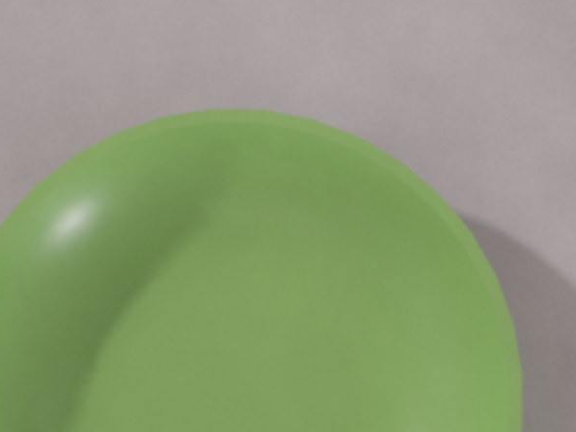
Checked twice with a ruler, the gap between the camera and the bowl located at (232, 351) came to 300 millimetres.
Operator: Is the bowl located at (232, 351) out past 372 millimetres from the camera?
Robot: no
